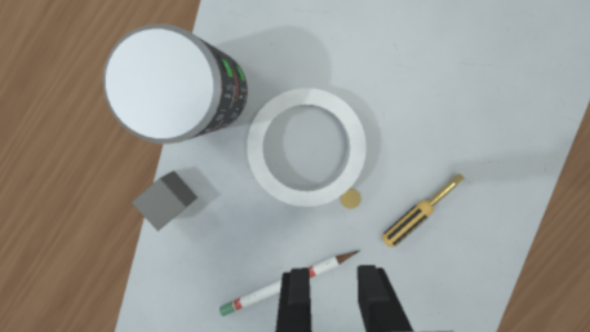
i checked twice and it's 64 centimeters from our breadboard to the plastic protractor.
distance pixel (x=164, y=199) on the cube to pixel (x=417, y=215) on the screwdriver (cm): 22.4
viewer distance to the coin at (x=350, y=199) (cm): 34
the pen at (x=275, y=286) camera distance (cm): 35
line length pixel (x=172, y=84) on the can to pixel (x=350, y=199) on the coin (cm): 19.3
